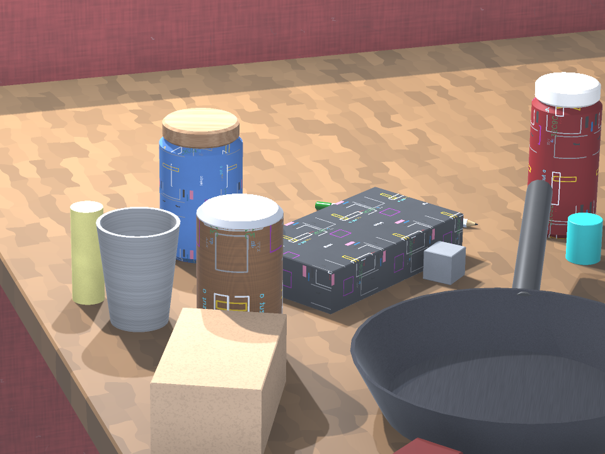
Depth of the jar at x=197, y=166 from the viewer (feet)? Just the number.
6.6
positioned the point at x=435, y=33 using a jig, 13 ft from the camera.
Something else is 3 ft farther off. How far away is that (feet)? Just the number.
16
